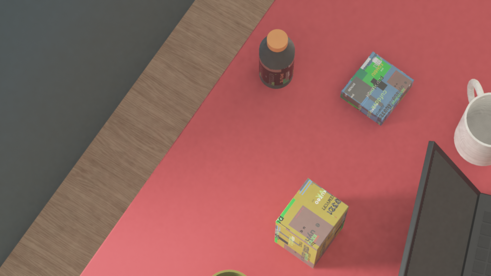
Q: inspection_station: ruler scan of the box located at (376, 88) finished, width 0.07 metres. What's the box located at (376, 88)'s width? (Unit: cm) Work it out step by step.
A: Physical span = 7.0 cm (given)
So the width is 7.0 cm.
